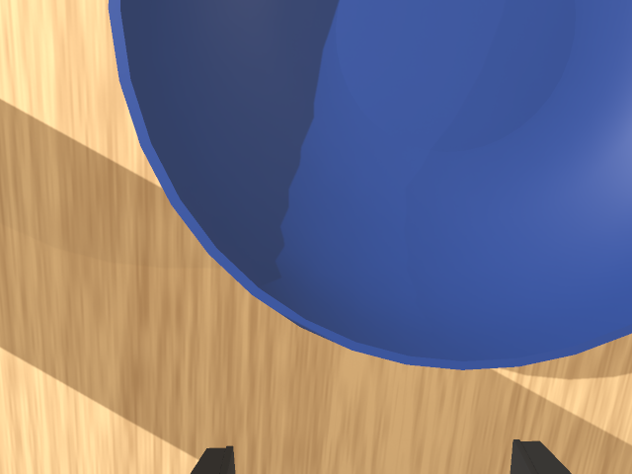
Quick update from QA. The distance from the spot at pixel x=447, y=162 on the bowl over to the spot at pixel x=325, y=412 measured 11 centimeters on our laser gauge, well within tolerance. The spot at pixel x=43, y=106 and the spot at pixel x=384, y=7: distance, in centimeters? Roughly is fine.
About 12 centimeters
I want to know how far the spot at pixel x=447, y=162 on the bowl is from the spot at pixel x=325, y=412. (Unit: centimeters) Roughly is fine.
11 centimeters
